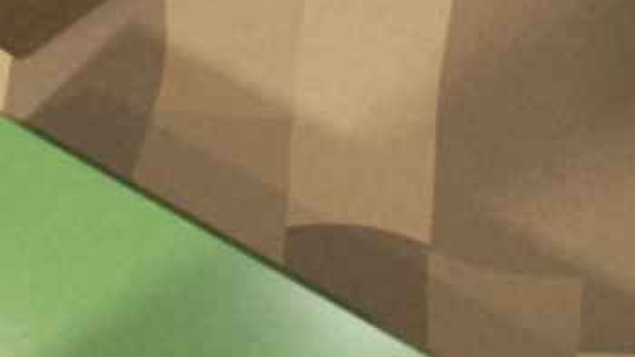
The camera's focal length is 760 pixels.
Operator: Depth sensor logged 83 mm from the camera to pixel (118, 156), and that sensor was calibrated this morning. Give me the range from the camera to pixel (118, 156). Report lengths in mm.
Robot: 83 mm
